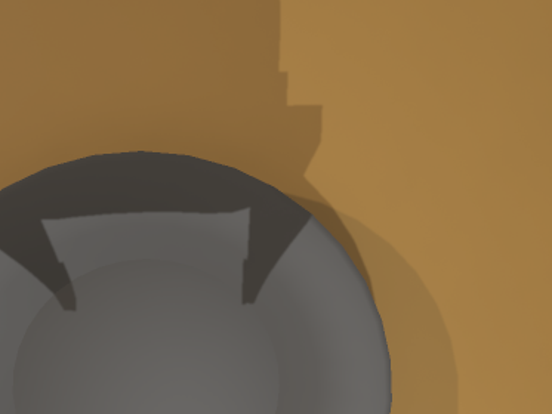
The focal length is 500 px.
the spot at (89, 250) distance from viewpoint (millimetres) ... 198
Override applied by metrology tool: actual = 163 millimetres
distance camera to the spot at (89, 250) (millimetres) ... 163
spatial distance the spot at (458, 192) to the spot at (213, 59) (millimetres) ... 100
